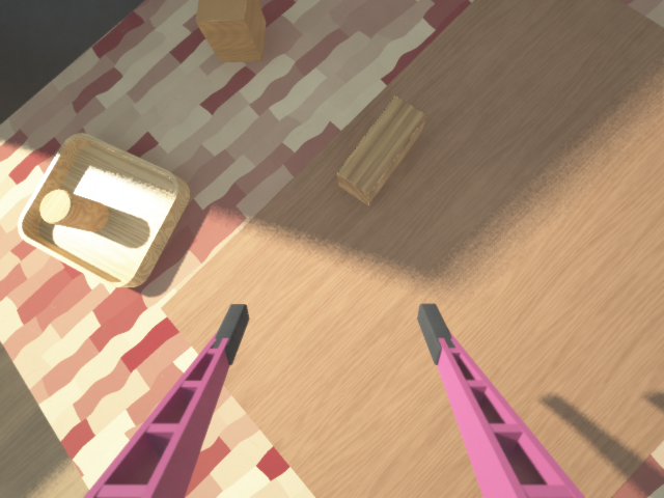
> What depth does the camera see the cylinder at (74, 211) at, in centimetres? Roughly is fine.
In camera coordinates, the cylinder at (74, 211) has a depth of 23 centimetres.
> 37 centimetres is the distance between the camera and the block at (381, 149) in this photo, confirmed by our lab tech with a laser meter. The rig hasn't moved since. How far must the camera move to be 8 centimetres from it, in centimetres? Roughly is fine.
That comes to 29 centimetres.
